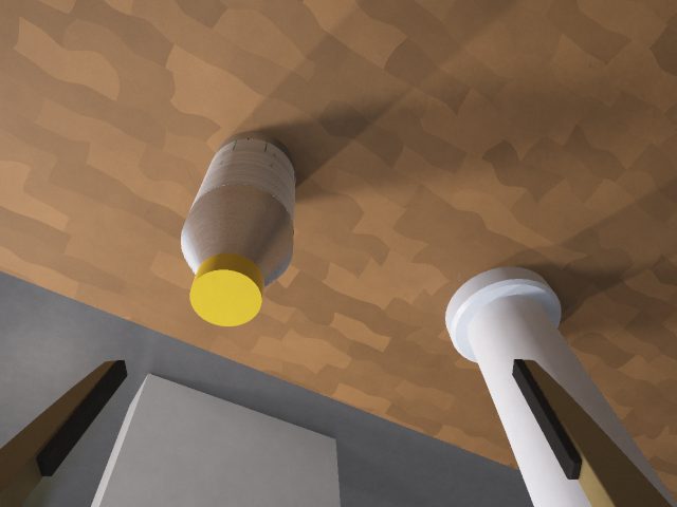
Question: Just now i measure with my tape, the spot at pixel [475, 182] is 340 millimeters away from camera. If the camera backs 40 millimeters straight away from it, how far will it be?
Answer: 380 millimeters.

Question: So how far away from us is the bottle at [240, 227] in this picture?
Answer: 218 millimeters.

